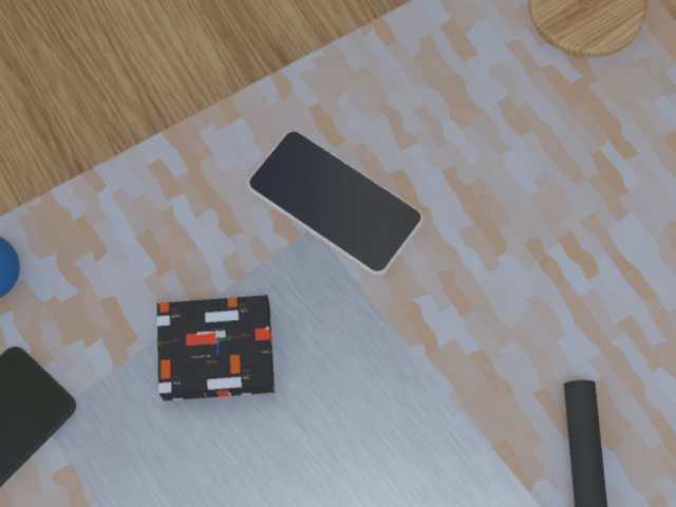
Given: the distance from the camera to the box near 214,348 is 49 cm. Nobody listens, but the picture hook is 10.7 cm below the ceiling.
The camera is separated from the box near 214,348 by 49 cm.
